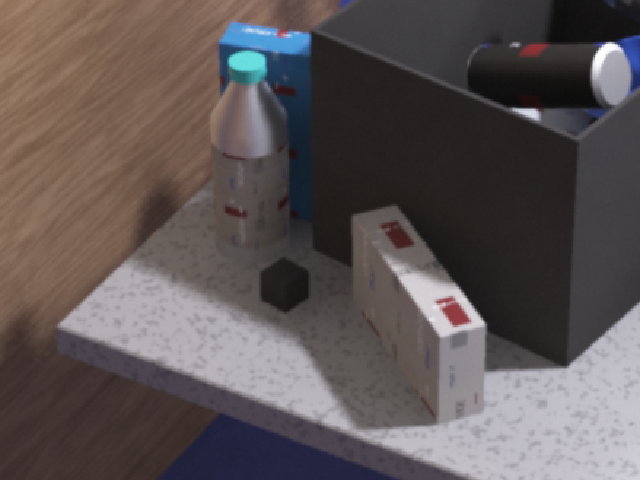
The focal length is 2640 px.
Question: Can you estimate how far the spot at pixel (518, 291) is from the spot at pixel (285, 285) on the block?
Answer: 0.2m

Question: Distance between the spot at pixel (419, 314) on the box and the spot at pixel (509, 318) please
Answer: 0.1m

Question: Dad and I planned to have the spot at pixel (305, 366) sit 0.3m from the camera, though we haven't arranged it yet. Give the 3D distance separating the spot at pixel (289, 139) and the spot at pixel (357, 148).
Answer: 0.1m

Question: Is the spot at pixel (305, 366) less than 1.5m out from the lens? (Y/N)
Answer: N

